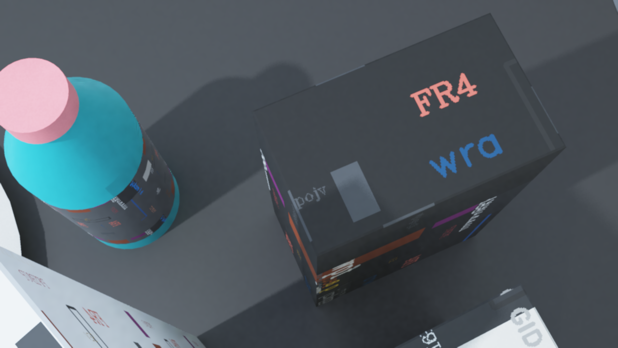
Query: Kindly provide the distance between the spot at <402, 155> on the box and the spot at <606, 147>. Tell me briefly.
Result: That's roughly 222 millimetres.
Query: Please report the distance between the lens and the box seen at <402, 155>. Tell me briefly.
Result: 270 millimetres.
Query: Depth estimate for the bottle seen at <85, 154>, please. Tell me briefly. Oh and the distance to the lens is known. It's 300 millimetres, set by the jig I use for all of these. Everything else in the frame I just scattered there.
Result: The answer is 300 millimetres.
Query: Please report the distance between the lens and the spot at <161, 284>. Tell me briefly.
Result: 414 millimetres from the camera.
